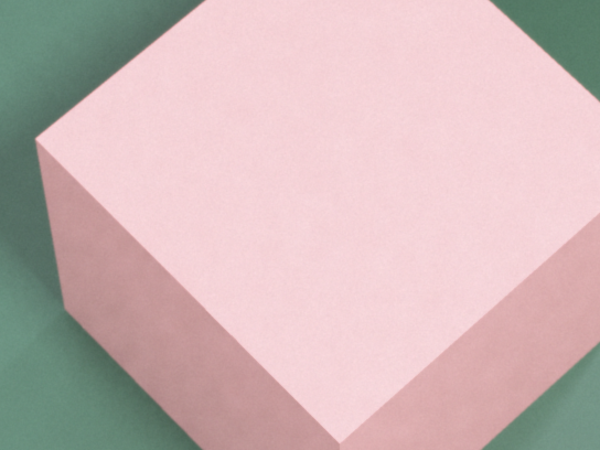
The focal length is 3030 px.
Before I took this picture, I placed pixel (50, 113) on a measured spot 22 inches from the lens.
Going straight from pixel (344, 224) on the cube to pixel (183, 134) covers 1 inch.
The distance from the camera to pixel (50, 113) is 22 inches.
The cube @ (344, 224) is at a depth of 19 inches.
